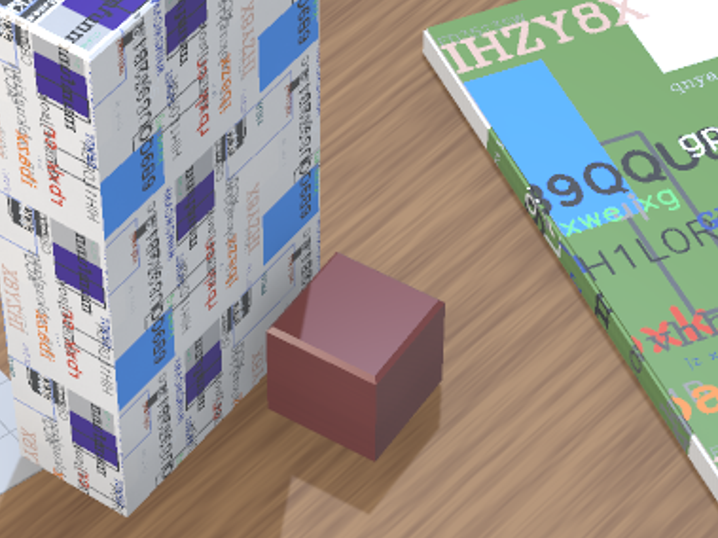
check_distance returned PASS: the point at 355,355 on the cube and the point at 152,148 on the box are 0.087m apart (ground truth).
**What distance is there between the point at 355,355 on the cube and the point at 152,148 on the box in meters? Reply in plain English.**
I get 0.087 meters.

